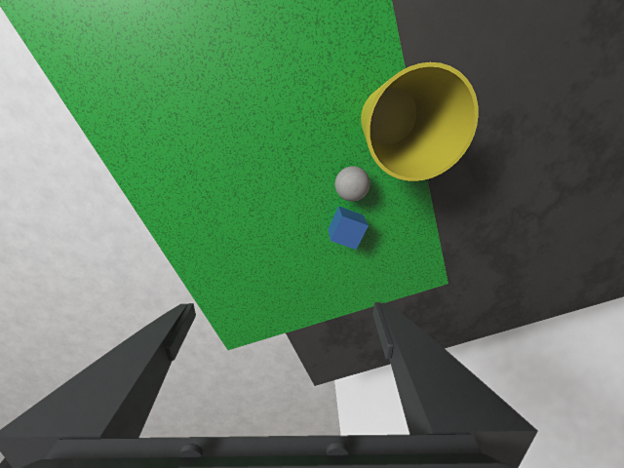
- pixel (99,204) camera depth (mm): 1262
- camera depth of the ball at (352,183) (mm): 327
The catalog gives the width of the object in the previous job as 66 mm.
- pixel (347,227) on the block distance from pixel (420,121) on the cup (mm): 139
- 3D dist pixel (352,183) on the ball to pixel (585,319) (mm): 665
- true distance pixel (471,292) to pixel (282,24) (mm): 419
